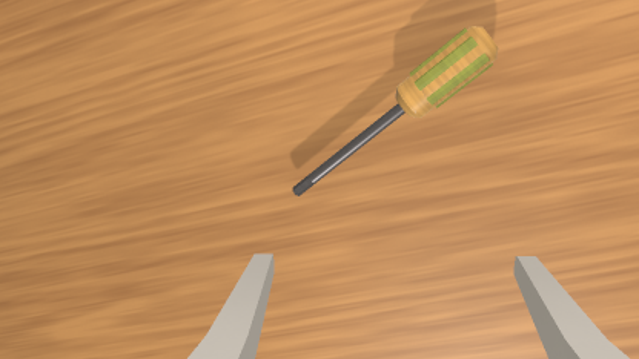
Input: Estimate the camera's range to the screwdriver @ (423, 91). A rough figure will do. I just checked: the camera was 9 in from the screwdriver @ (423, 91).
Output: Using the given value, 9 in.
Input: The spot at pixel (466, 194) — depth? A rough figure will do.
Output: That's 10 in.
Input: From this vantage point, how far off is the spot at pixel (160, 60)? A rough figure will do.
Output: It's 11 in away.
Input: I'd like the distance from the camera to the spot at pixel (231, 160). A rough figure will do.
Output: 11 in from the camera.
